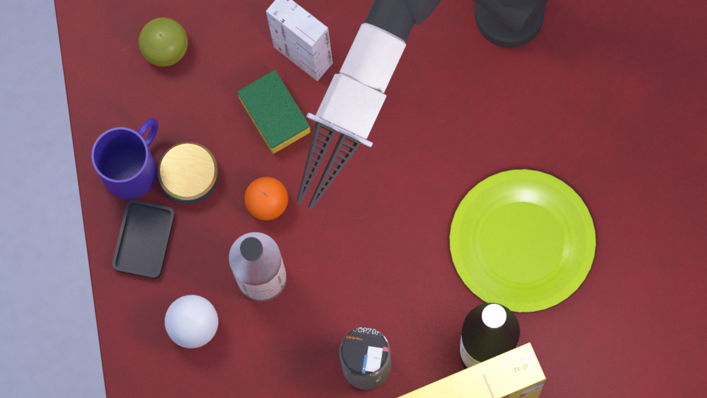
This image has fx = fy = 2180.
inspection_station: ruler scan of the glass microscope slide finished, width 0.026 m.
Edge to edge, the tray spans 0.07 m.
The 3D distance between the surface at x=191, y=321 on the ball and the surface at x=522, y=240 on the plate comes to 0.48 m.
